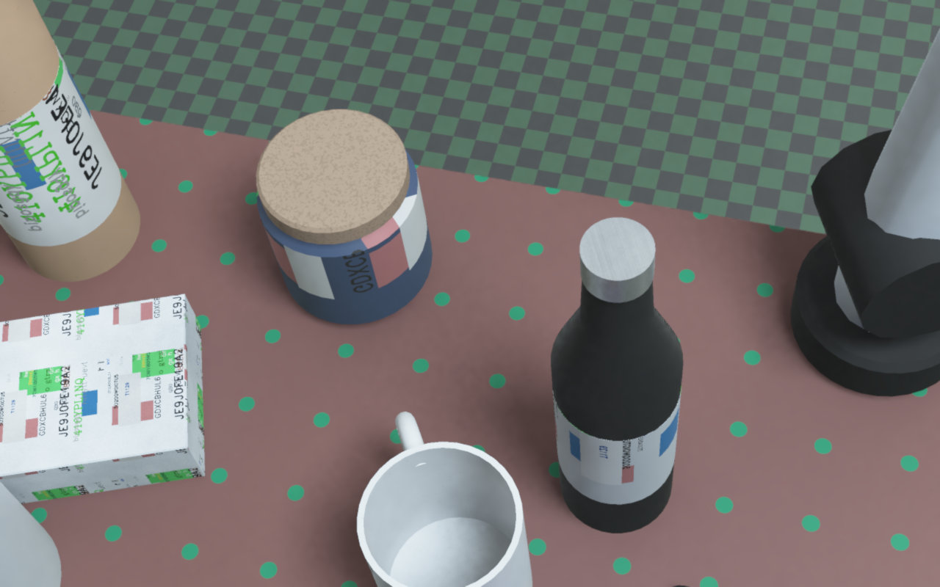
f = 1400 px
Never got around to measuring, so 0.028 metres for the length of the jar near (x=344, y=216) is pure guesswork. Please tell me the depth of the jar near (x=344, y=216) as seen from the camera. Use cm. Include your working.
True size ~ 12.4 cm
Endpoints: (314, 113), (375, 320)
Apparent size = sqrt((375 - 314)**2 + (320 - 113)**2) = 216 px
Distance = focal length * true size / apparent size = 1400 * 12.4 / 216 = 80.4 cm
